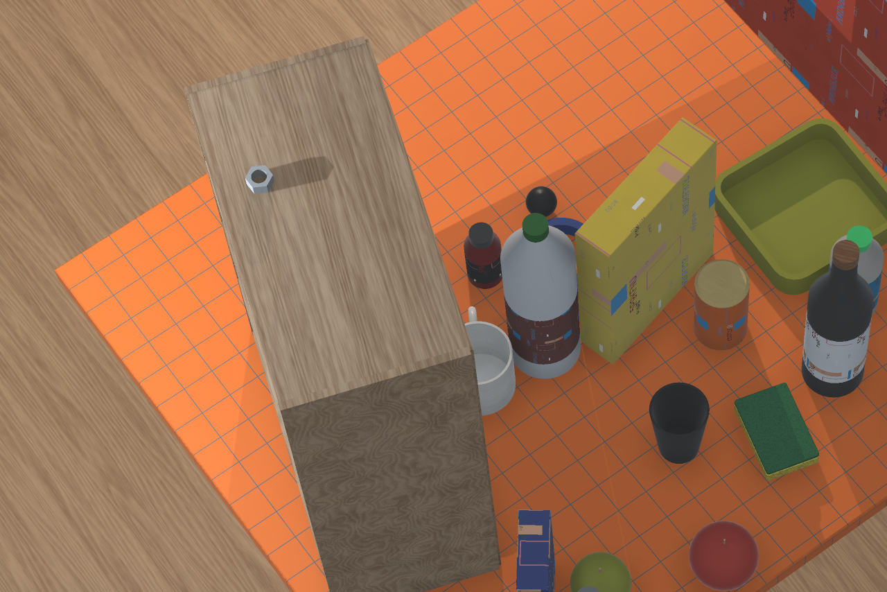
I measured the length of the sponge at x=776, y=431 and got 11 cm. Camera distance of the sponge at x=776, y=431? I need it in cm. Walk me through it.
Physical size ≈ 11.0 cm (given)
Edge pixels: (758, 391), (794, 470)
Size in the image = sqrt((794 - 758)^2 + (470 - 391)^2) = 87 px
Focal length ≈ 2880 px
Distance from the camera = focal length * physical size / size in the image = 2880 * 11.0 / 87 = 364.1 cm
